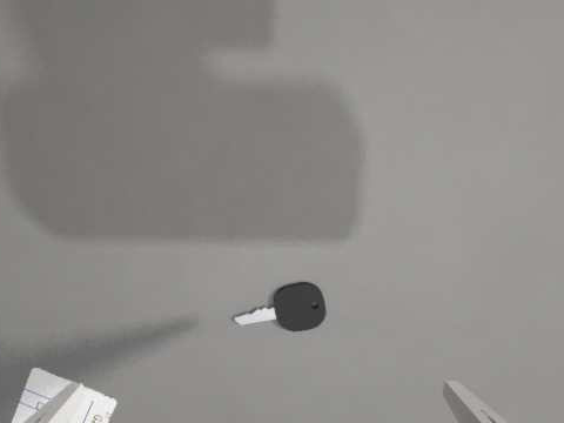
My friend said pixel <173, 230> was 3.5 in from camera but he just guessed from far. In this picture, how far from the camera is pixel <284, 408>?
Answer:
7.6 in
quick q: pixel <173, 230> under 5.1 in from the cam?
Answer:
no
